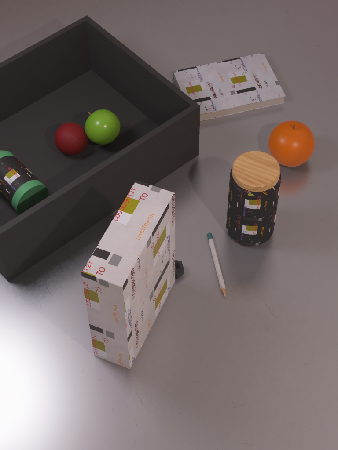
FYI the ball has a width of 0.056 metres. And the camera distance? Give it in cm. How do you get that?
Physical span ≈ 5.6 cm, as given
Endpoints: (56, 131), (85, 146)
Span in pixels = √((85 - 56)² + (146 - 131)²) = 33 px
Focal length ≈ 880 px
Depth = focal length · physical span / span in pixels = 880 · 5.6 / 33 = 149.3 cm
